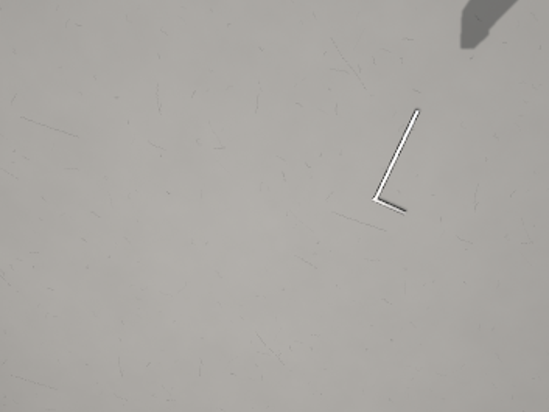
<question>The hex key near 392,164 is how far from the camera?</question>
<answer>14.2 inches</answer>
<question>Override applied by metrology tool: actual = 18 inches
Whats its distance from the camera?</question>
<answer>18 inches</answer>
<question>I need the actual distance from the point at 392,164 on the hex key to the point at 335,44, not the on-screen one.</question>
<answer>4.7 inches</answer>
